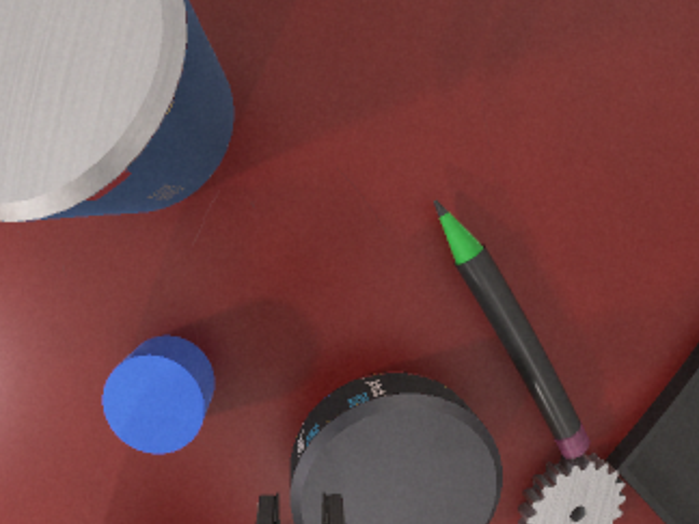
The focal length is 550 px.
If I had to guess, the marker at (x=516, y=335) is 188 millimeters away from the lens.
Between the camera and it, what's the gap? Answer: The depth is 214 millimeters.
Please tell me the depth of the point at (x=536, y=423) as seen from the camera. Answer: Looks like 235 millimeters.
